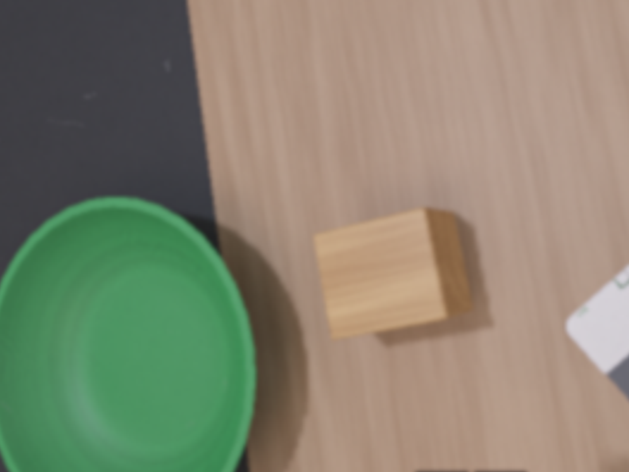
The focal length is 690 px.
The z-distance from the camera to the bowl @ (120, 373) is 0.262 m.
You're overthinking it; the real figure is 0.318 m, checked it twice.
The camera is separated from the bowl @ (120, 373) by 0.318 m.
